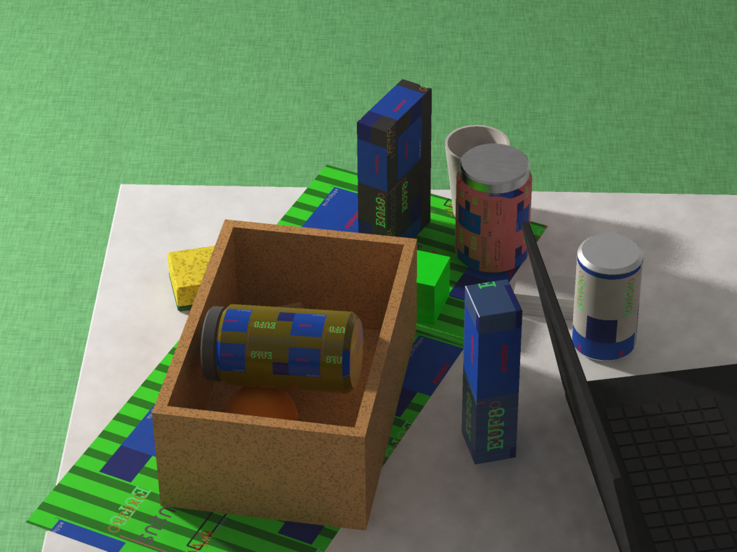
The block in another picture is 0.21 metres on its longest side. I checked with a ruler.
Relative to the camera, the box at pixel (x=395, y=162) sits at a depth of 2.35 metres.
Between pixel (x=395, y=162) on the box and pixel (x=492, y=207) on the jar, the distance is 0.11 metres.
